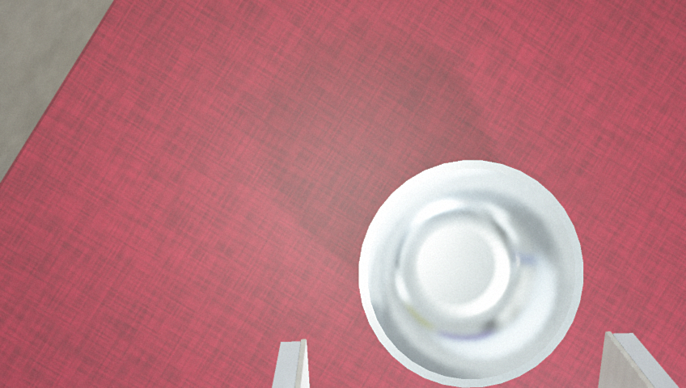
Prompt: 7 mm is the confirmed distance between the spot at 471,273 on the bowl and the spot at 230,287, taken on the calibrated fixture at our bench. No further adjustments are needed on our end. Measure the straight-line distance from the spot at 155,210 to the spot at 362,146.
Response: approx 85 mm

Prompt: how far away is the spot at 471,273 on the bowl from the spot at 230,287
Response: That 7 mm doesn't fit this picture. I'd estimate 96 mm.

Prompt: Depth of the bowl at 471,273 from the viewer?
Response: Around 229 mm.

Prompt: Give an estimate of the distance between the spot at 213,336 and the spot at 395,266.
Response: Roughly 78 mm in a straight line.

